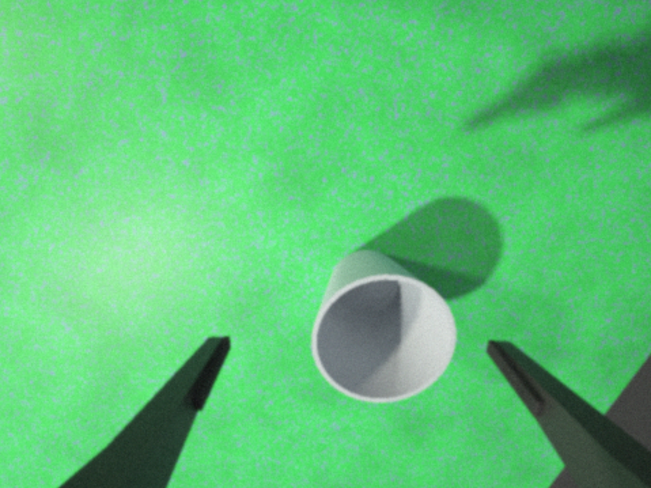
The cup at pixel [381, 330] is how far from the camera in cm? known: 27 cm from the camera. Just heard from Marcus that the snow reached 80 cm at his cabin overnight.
27 cm
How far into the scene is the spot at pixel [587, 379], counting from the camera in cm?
31.9 cm
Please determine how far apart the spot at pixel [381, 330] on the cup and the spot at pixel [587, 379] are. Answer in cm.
22.5 cm
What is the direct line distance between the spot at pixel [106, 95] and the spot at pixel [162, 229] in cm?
10.9 cm
